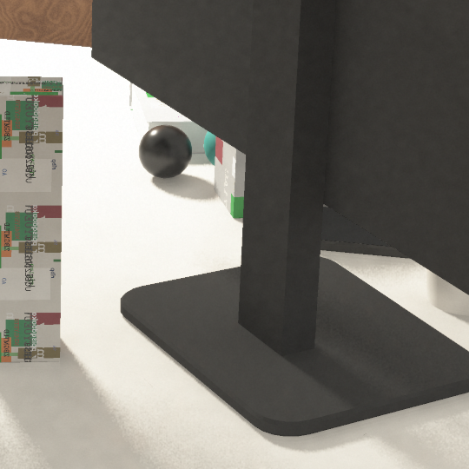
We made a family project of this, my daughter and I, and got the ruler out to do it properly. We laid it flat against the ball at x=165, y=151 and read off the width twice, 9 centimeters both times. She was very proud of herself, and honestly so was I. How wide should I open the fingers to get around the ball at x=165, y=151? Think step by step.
Actual span = 9.0 cm (your figure)
Answer: 9.0 cm
